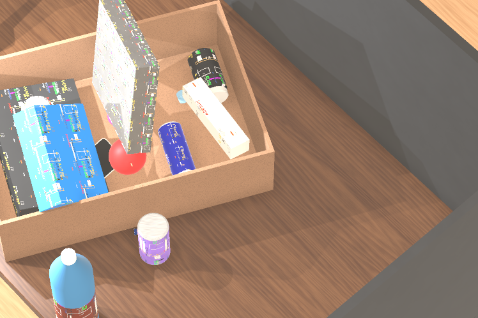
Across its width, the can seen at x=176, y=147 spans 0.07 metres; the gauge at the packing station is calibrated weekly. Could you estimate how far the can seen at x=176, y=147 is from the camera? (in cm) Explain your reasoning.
Physical size ~ 7.0 cm, as given
Edge pixels: (164, 151), (186, 144)
Size in the image = sqrt((186 - 164)**2 + (151 - 144)**2) = 23 px
Focal length ~ 2070 px
Distance from the camera = focal length * physical size / size in the image = 2070 * 7.0 / 23 = 630.0 cm
